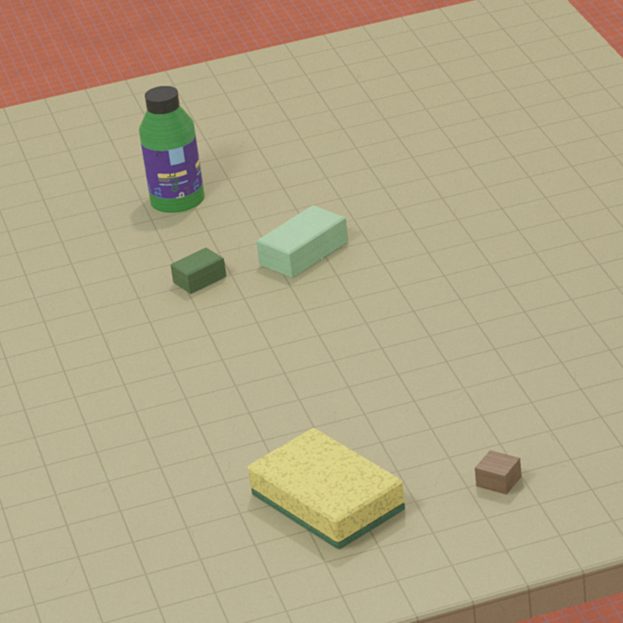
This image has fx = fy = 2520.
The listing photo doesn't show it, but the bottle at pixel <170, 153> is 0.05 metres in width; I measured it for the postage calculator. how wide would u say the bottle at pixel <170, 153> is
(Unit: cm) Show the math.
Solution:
Physical size ≈ 5.0 cm (your figure)
There's nothing to calculate: the width is 5.0 cm.
